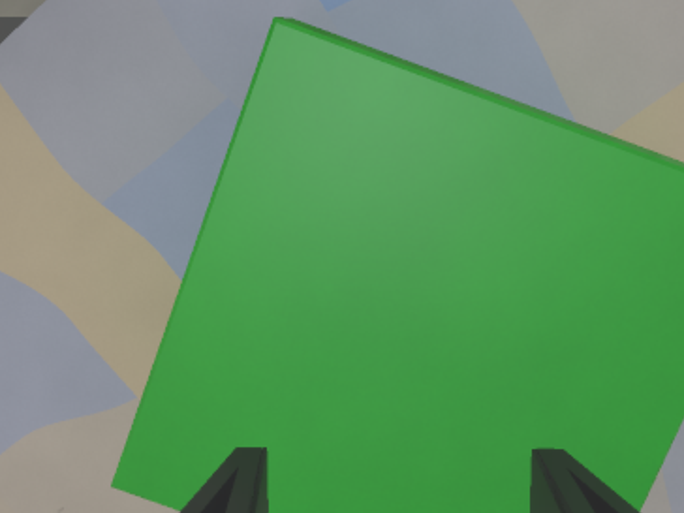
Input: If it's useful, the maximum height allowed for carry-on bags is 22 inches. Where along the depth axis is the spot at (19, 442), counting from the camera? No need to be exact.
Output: 9 inches
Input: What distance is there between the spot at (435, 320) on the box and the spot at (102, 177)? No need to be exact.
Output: 4 inches
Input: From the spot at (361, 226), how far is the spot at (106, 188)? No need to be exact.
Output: 3 inches
